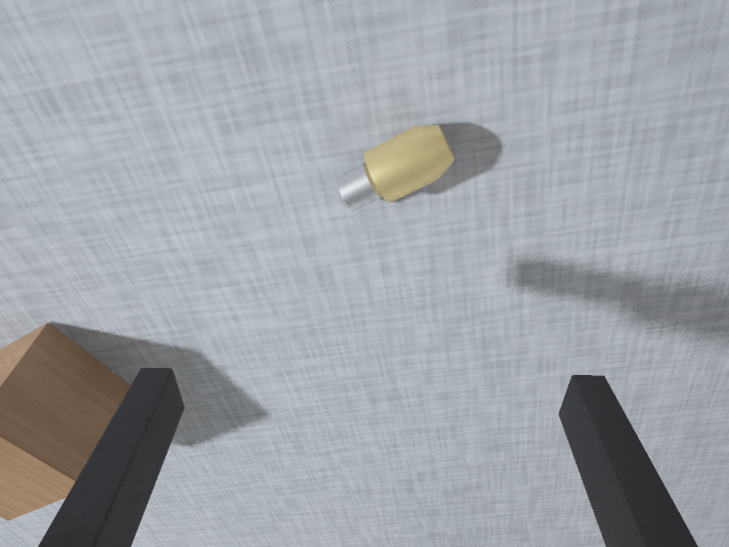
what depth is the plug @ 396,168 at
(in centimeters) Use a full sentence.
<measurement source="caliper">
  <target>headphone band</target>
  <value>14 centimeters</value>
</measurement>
The camera is separated from the plug @ 396,168 by 15.6 centimeters.
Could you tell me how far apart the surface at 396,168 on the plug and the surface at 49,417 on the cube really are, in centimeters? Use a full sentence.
The vector from the surface at 396,168 on the plug to the surface at 49,417 on the cube has a length of 16.7 centimeters.
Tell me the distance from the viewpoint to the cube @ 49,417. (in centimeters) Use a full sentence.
In camera coordinates, the cube @ 49,417 has a depth of 20 centimeters.
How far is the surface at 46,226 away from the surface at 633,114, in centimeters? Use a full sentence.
Between the surface at 46,226 and the surface at 633,114, the distance is 21 centimeters.
